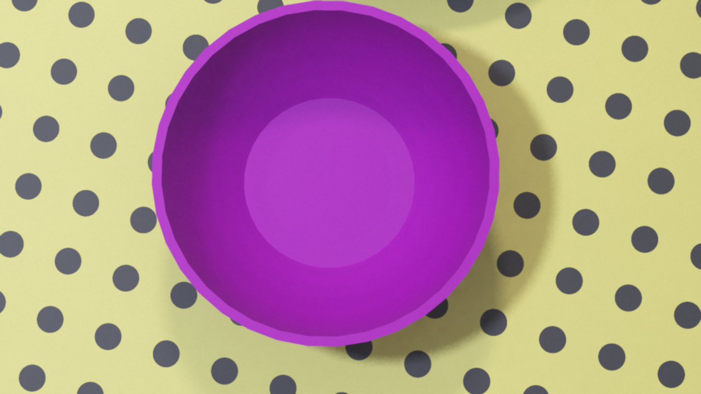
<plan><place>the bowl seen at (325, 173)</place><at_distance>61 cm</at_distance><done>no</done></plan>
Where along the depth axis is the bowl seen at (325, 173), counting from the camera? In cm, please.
53.9 cm

